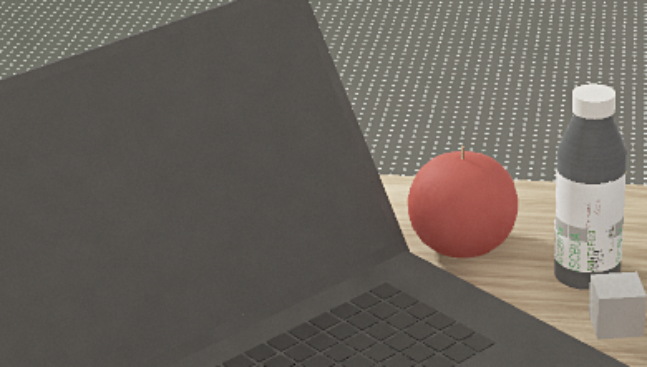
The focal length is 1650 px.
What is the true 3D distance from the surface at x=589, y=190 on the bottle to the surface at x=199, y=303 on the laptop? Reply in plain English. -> Looks like 28.4 cm.
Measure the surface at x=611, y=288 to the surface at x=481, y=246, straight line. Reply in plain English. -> I get 11.8 cm.
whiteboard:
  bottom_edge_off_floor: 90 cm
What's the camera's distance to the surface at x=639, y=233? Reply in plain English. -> 126.3 cm or so.
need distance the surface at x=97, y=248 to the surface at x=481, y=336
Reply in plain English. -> 26.7 cm or so.
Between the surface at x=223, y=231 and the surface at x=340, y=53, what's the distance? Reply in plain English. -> Somewhere around 218.8 cm.
